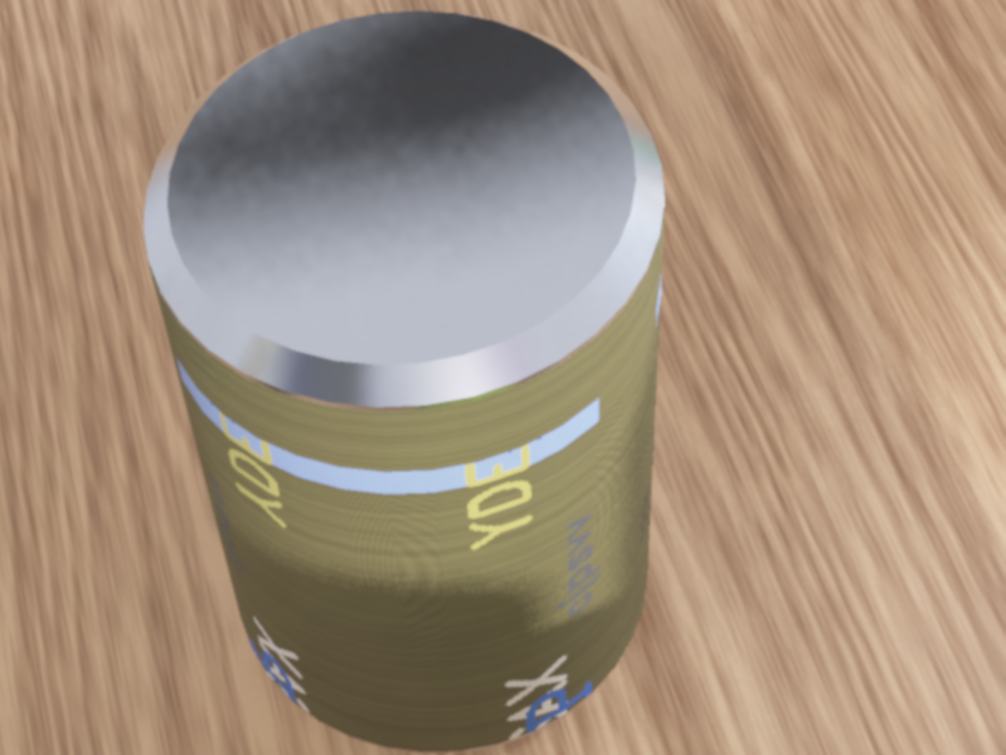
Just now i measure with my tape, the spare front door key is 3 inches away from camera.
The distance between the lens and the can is 11 inches.
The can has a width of 3 inches.
